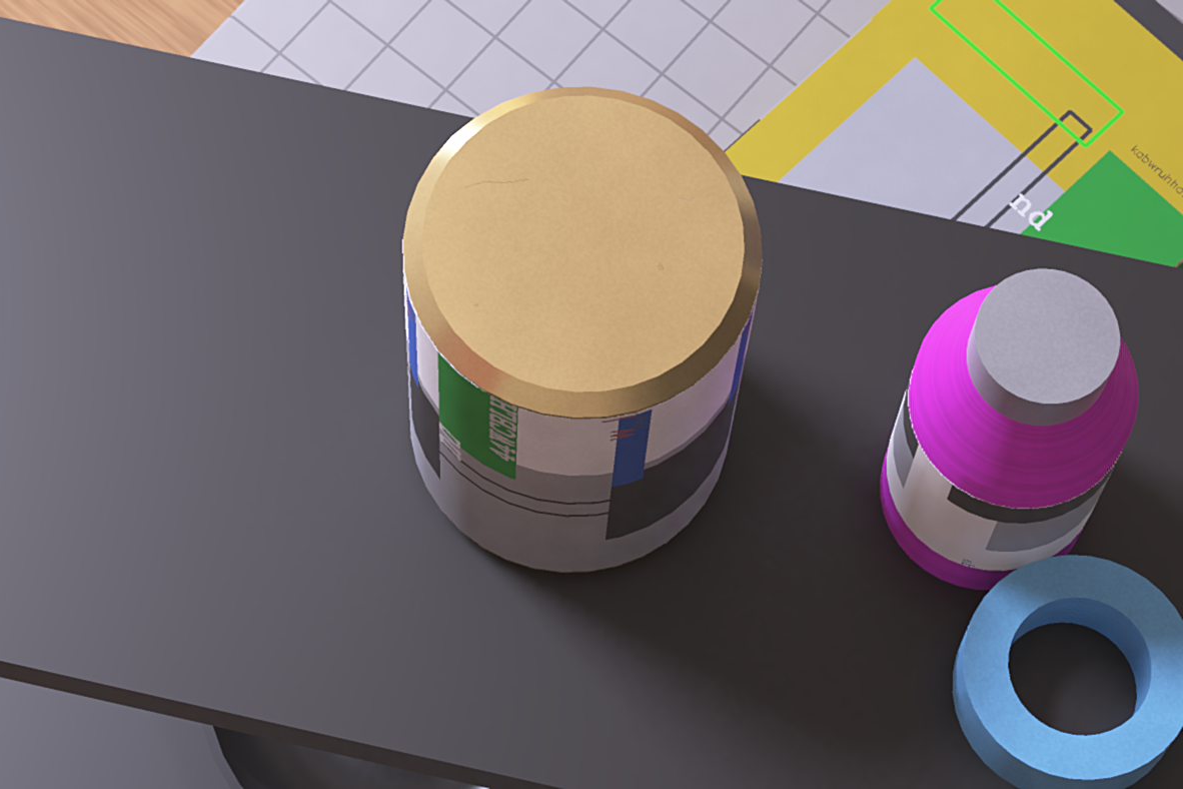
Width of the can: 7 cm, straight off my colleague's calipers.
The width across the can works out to 7 cm.
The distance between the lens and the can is 70 cm.
